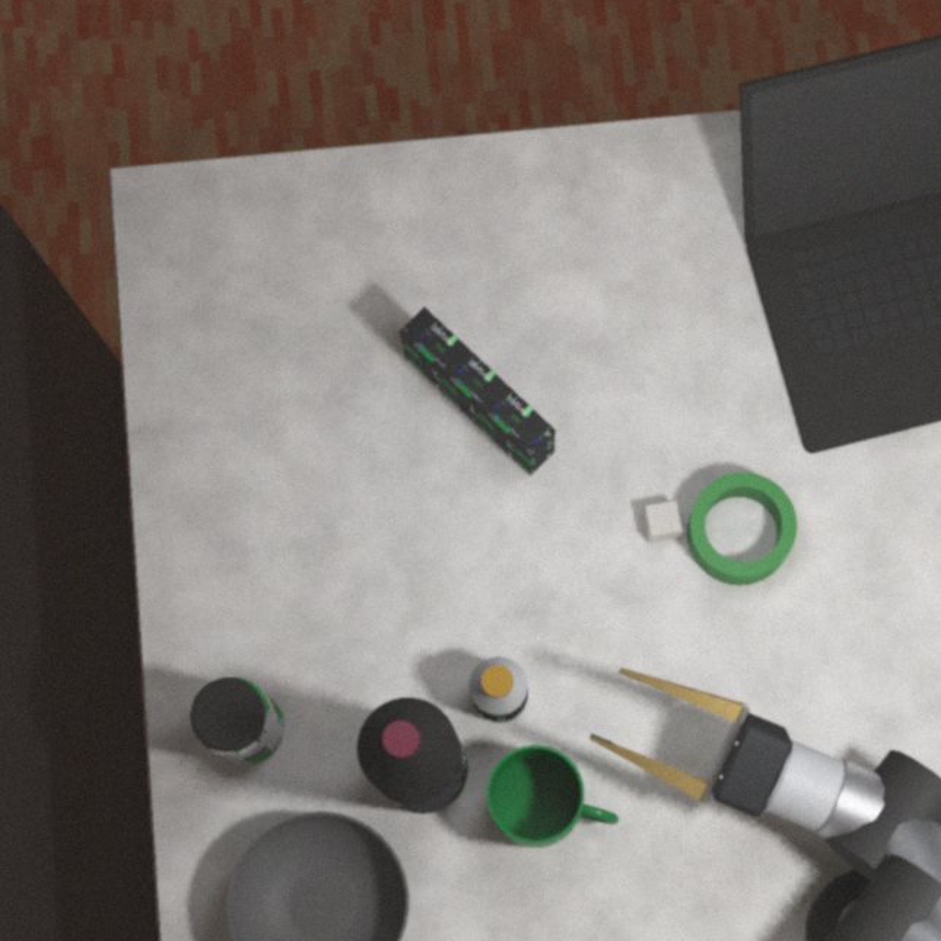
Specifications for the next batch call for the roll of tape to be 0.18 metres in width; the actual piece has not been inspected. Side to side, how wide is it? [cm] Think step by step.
Depth ≈ 194.8 cm
Edges: (694, 504), (789, 552)
Size in pixels = √((789 - 694)² + (552 - 504)²) = 106 px
Focal length ≈ 1980 px
Real size = depth × size in pixels / focal length = 194.8 × 106 / 1980 = 10.4 cm
